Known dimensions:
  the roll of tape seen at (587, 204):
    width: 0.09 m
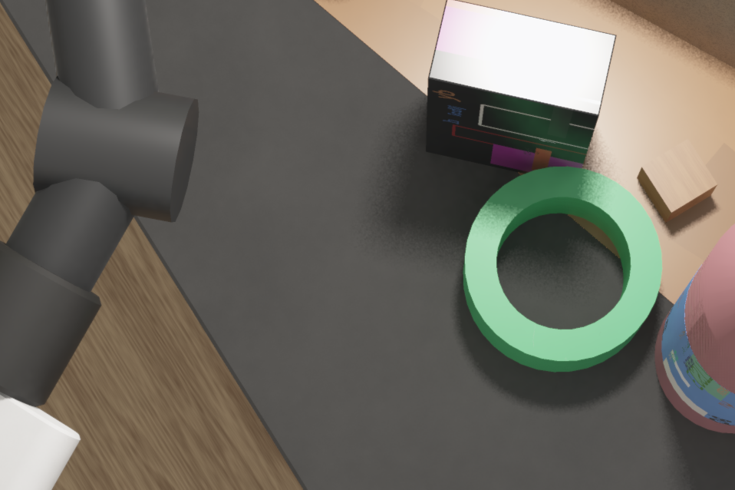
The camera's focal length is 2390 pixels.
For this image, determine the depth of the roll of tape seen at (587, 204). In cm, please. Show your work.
True size = 9.0 cm (as stated)
Opposite edges: (463, 269), (661, 269)
Size in pixels = 661 - 463 = 198 px
Depth = focal length · true size / size in pixels = 2390 · 9.0 / 198 = 108.6 cm
